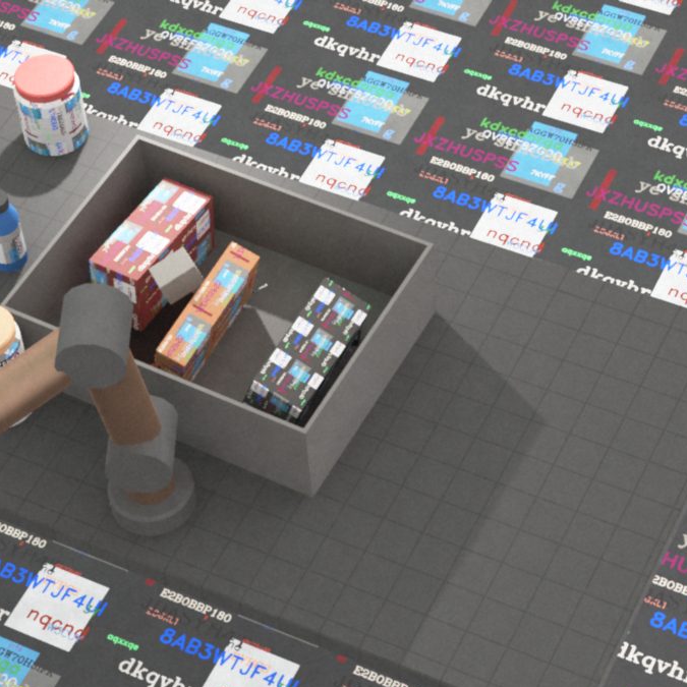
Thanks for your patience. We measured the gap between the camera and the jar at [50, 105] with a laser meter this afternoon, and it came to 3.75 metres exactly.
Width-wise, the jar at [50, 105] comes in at 0.11 metres.
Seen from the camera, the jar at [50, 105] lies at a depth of 3.75 metres.
